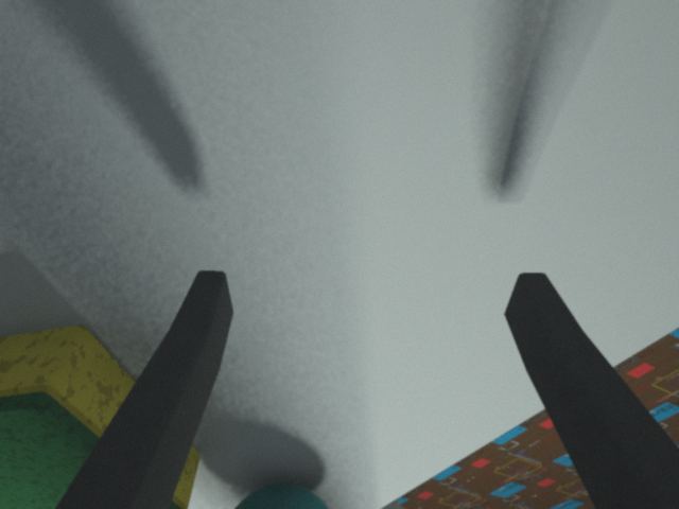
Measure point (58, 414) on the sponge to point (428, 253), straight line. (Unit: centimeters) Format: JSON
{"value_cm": 13.2}

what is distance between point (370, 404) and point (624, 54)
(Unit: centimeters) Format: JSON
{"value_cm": 16}

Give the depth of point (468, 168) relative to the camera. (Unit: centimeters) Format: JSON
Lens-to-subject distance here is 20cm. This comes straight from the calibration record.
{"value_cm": 20}

